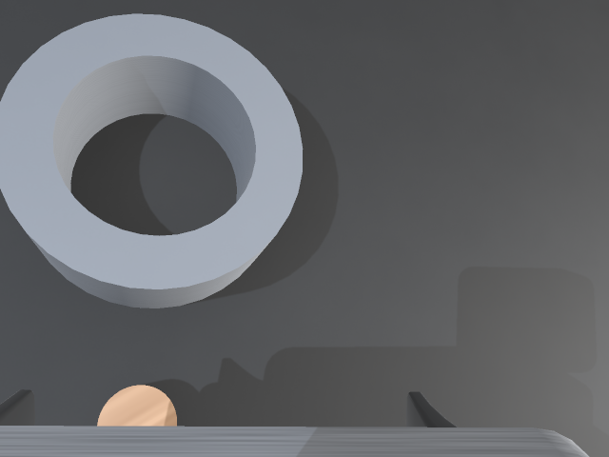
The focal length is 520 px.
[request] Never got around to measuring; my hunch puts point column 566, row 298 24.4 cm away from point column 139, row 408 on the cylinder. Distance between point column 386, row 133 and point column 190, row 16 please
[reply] About 12.3 cm apart.
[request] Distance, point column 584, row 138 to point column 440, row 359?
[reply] approx 17.7 cm
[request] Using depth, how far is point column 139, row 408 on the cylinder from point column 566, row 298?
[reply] I'd say 23.1 cm.
